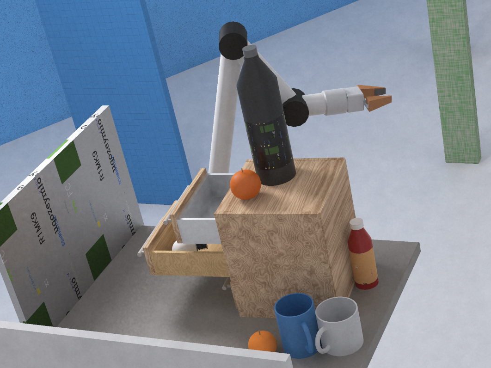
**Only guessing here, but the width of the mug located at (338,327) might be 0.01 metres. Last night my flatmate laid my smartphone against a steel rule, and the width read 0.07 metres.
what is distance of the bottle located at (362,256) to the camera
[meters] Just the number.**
2.34

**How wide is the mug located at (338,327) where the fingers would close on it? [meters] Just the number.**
0.09

